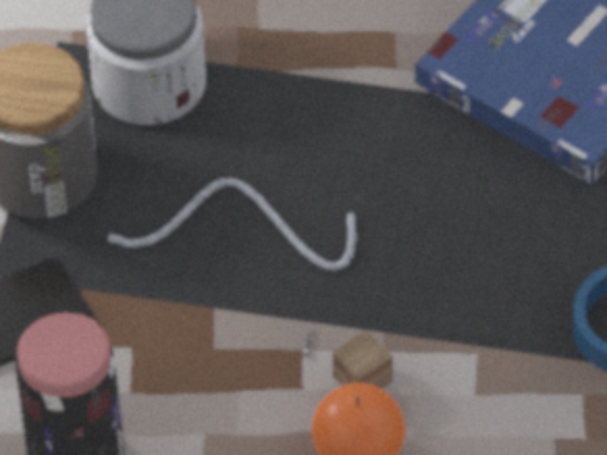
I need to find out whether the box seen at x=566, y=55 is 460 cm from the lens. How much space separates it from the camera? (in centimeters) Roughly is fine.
About 365 cm.
